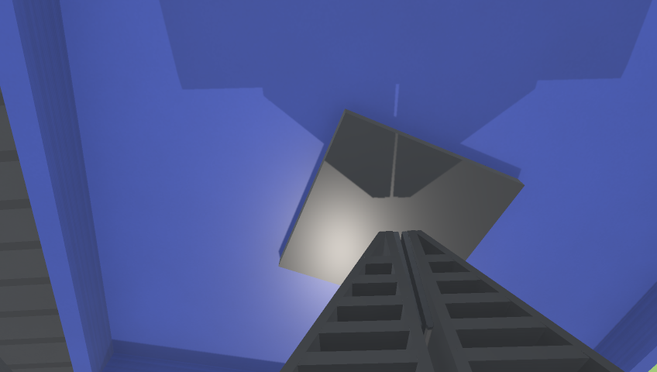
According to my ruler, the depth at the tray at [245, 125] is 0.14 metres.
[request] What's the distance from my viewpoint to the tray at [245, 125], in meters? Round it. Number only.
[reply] 0.14
